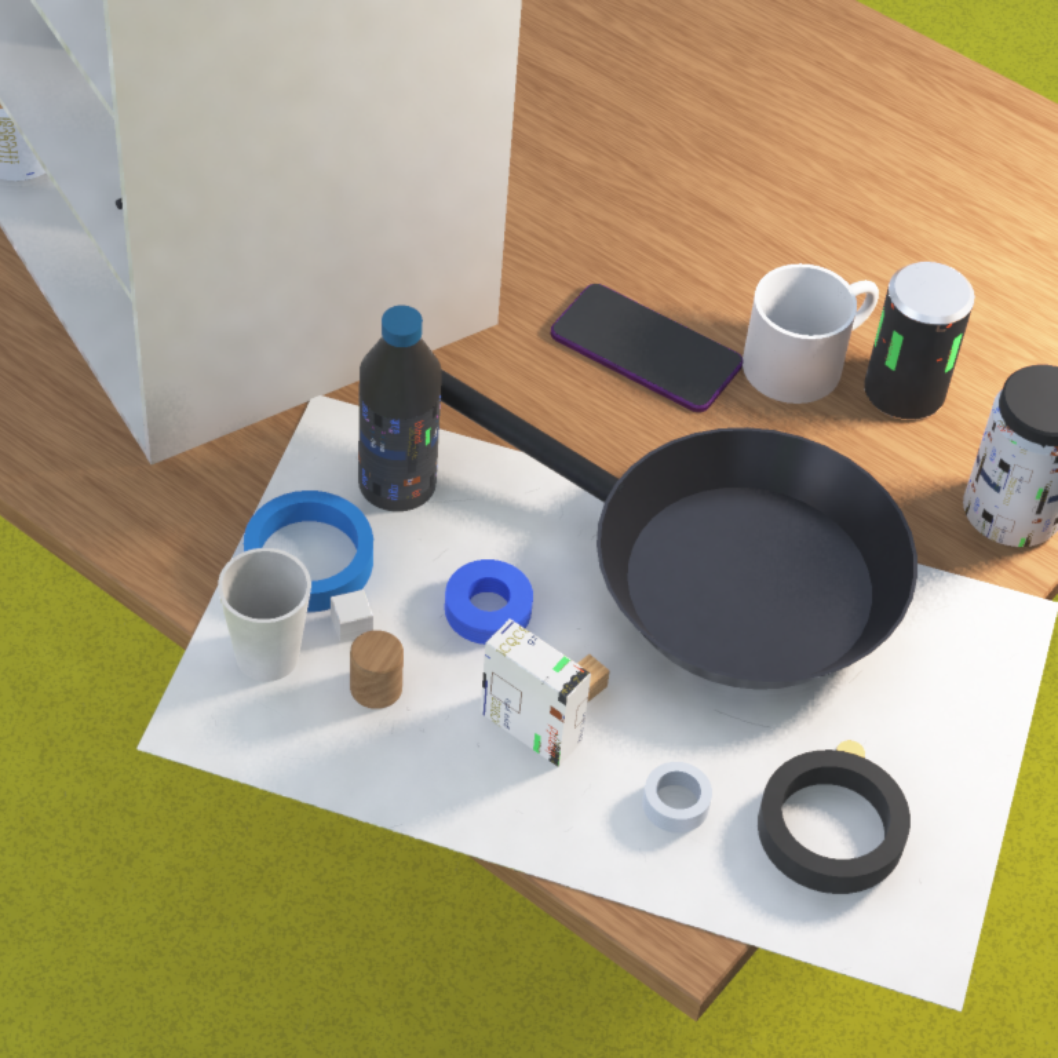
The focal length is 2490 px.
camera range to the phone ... 204 centimeters
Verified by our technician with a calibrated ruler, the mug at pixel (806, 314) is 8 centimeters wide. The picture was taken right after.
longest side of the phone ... 15 centimeters
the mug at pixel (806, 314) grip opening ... 8 centimeters
